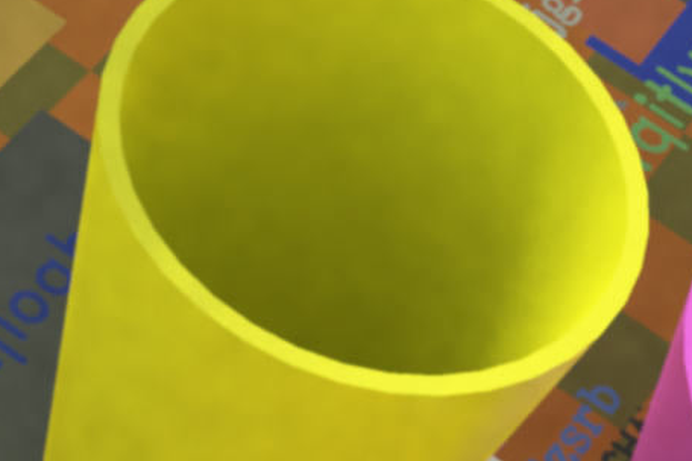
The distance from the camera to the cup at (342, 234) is 466 mm.
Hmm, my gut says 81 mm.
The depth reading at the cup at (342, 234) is 466 mm.
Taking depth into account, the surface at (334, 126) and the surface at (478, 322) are 38 mm apart.
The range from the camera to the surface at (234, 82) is 439 mm.
